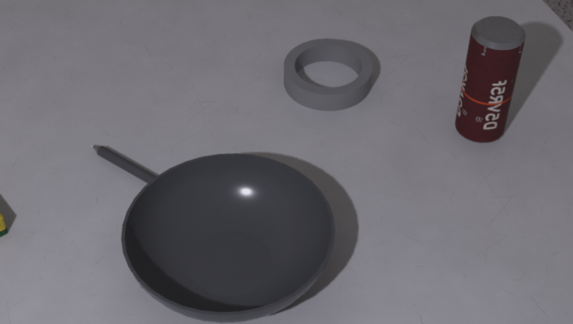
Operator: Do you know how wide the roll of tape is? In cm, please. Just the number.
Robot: 9.8
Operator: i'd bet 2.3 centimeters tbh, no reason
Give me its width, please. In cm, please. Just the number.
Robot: 9.8
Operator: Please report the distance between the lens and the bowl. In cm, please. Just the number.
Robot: 89.6
